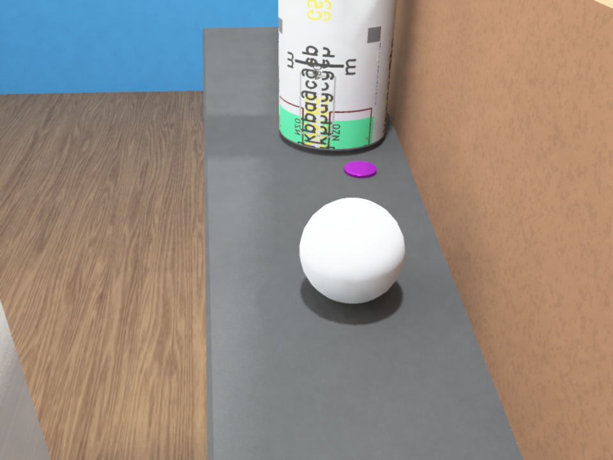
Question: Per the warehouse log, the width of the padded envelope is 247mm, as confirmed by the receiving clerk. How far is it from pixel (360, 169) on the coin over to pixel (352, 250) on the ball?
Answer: My estimate is 130mm.

